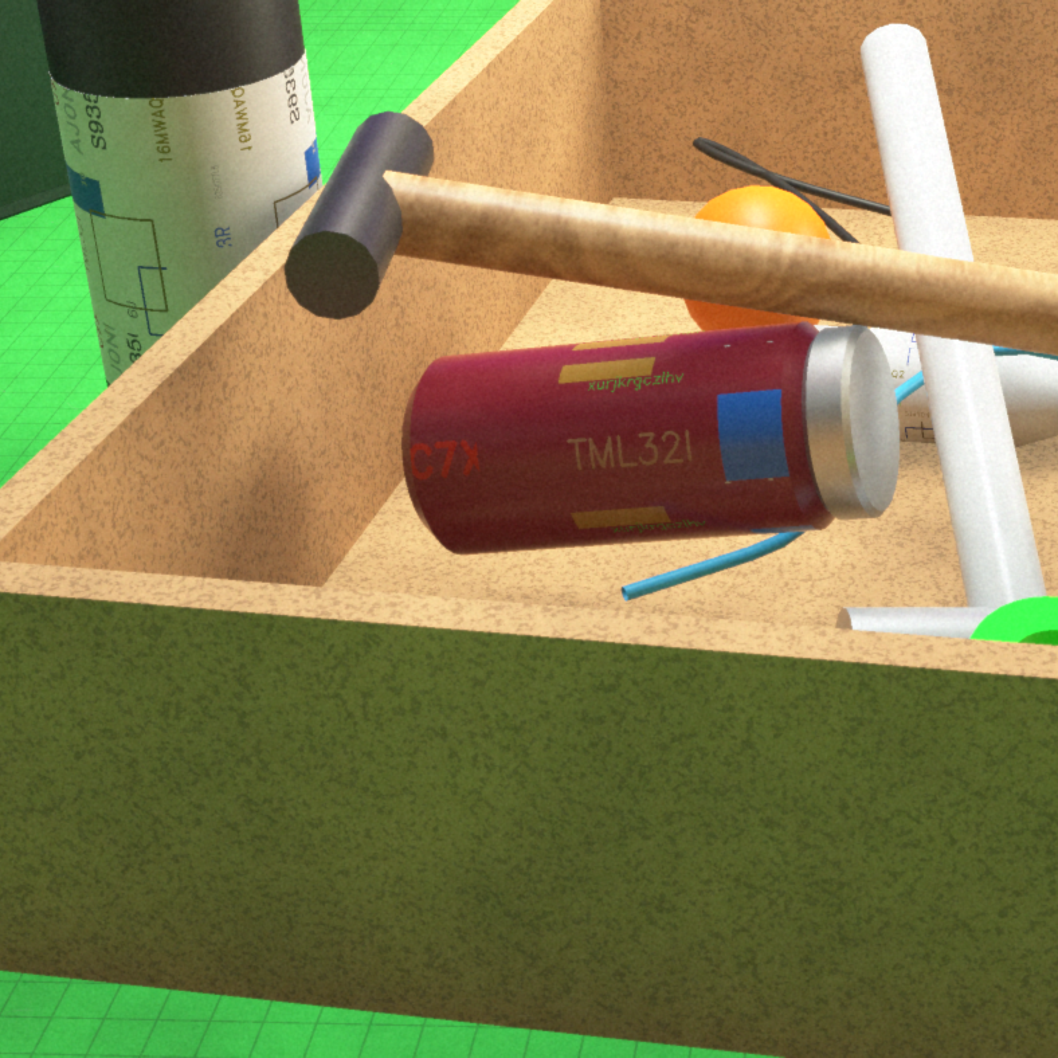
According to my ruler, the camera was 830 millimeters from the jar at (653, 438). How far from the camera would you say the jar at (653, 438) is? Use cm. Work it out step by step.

Distance = 83.0 cm (given)
Answer: 83.0 cm
